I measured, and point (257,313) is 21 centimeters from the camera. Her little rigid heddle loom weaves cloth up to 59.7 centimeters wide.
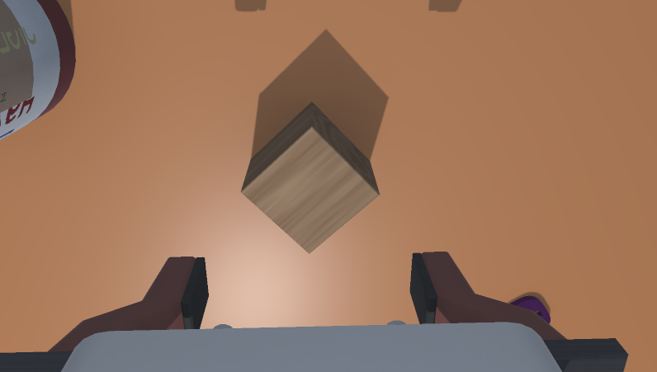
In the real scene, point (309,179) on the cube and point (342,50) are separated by 4.5 centimeters, point to point.
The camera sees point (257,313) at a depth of 21 centimeters.
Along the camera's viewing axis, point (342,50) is 17.1 centimeters out.
